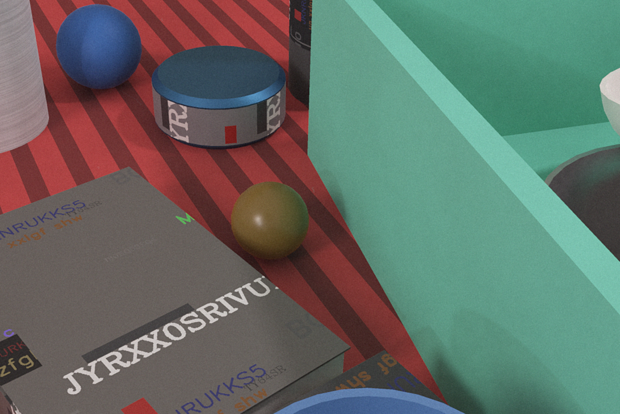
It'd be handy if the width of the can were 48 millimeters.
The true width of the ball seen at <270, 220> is 38 millimeters.
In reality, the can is 82 millimeters wide.
